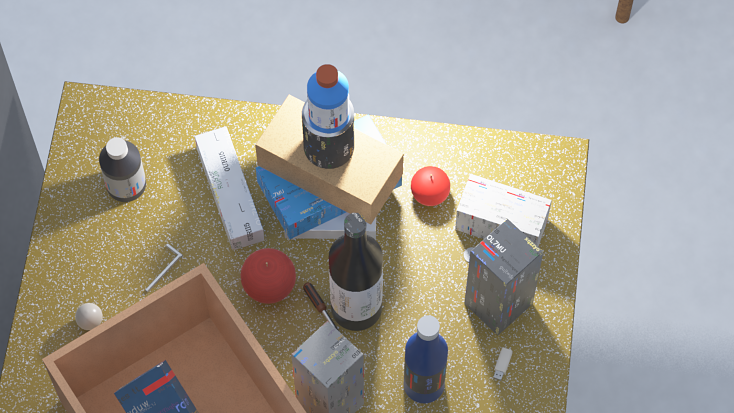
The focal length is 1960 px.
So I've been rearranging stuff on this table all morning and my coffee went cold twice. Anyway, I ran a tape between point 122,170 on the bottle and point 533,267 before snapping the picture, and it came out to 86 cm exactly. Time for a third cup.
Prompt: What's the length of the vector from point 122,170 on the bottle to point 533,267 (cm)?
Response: 86 cm.

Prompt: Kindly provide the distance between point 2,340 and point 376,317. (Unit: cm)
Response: ~98 cm.

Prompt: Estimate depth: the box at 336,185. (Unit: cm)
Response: ~386 cm.

